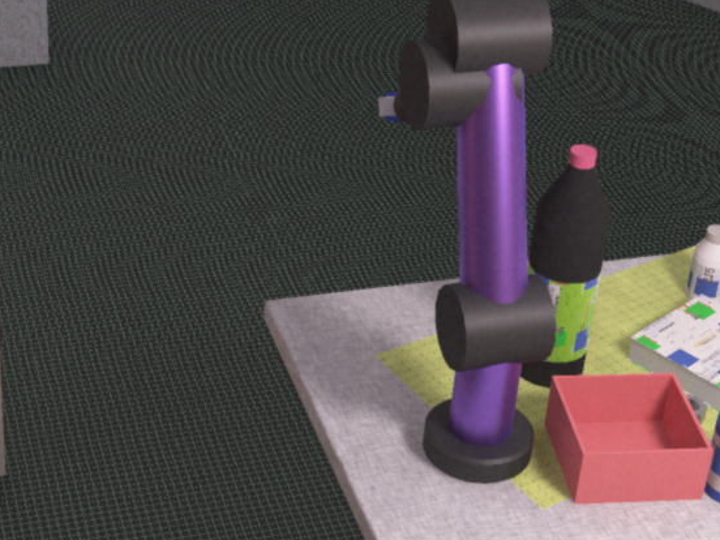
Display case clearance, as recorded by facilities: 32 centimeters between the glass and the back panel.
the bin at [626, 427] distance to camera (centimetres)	200
